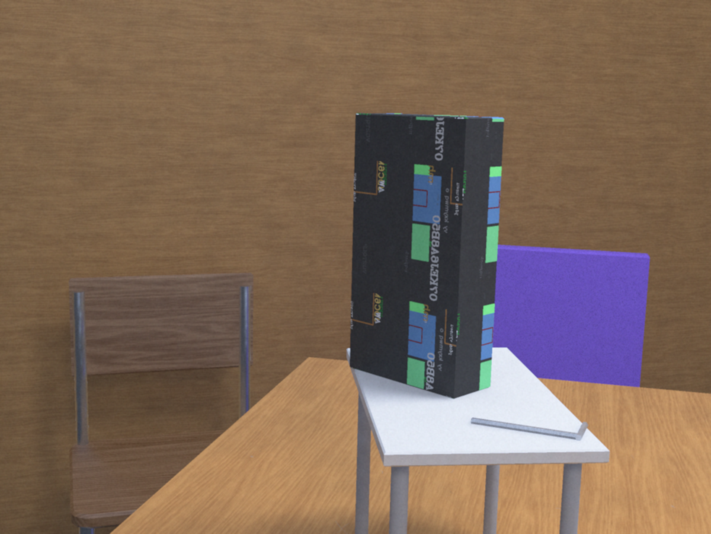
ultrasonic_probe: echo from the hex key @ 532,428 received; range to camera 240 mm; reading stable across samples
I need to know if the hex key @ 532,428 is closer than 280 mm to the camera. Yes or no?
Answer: yes
